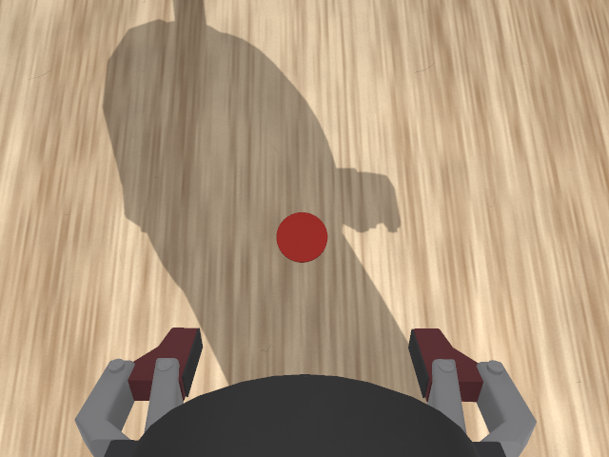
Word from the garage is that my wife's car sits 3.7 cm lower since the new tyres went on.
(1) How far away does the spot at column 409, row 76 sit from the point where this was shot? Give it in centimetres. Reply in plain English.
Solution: I'd say 22.6 cm.
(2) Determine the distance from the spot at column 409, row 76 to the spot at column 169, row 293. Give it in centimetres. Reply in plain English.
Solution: About 17.3 cm.
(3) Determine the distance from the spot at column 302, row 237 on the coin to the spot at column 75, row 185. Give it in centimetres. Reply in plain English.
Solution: Close to 12.1 cm.
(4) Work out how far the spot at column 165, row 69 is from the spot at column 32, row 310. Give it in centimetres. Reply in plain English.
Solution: Just about 14.3 cm.
